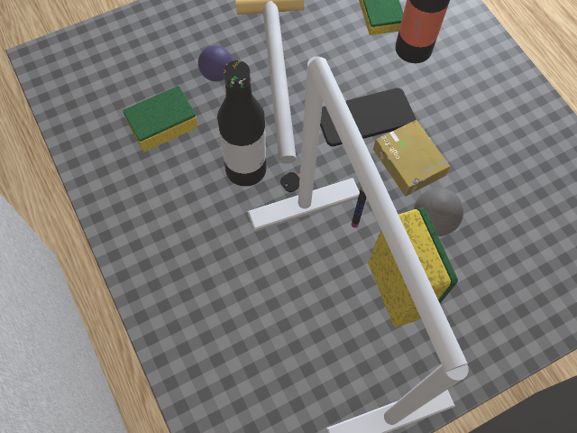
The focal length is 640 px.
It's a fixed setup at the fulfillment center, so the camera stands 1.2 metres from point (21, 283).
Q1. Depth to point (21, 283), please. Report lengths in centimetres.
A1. 120

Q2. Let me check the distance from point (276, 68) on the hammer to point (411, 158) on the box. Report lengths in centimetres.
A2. 26.1

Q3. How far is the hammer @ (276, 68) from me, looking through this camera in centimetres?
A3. 102.2

